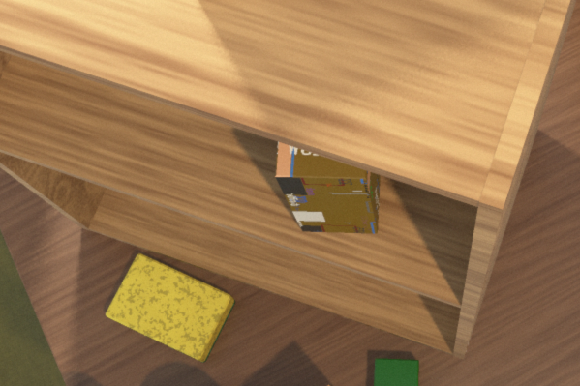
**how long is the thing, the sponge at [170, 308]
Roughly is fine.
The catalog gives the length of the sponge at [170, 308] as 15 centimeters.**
15 centimeters

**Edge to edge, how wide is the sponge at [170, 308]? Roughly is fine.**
about 9 centimeters

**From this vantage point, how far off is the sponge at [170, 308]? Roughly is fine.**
about 144 centimeters

